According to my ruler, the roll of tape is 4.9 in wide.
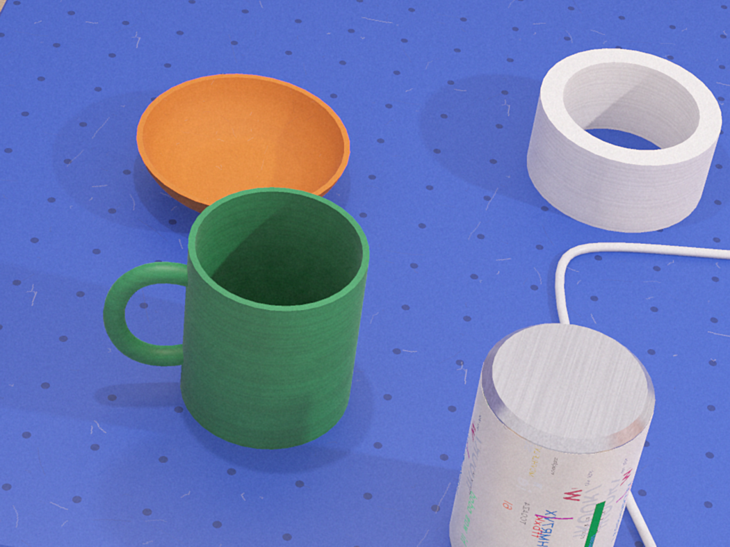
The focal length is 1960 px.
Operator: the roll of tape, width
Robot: 4.9 in
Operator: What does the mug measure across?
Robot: 6 in
